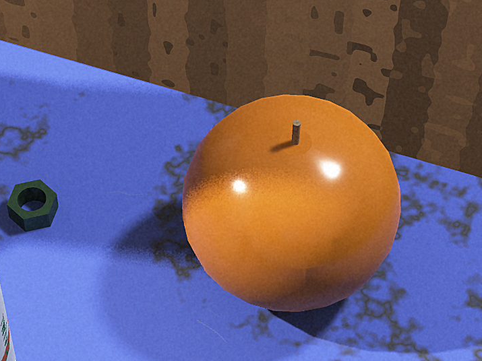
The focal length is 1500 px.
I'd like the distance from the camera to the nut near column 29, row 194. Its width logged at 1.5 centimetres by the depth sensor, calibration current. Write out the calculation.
Real size = 1.5 cm (as stated)
Edge pixels: (8, 210), (56, 200)
Size in pixels = sqrt((56 - 8)^2 + (210 - 200)^2) = 49 px
Distance from the camera = focal length * real size / size in pixels = 1500 * 1.5 / 49 = 45.9 cm
